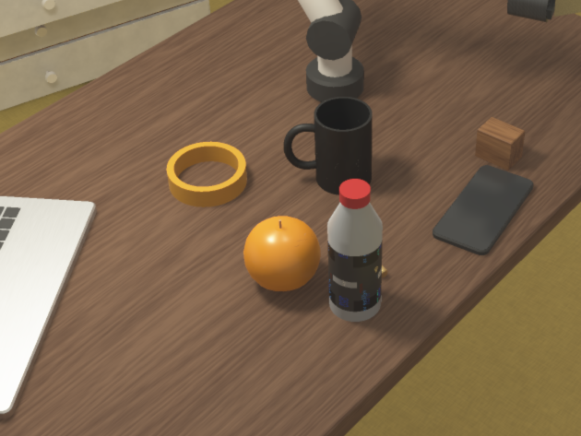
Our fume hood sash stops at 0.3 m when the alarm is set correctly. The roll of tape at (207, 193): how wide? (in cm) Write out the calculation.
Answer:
Distance from the camera ≈ 128.4 cm
Endpoints: (167, 174), (246, 174)
Span in pixels = 246 − 167 = 79 px
Focal length ≈ 1100 px
Real span = distance from the camera × span in pixels / focal length = 128.4 × 79 / 1100 = 9.2 cm
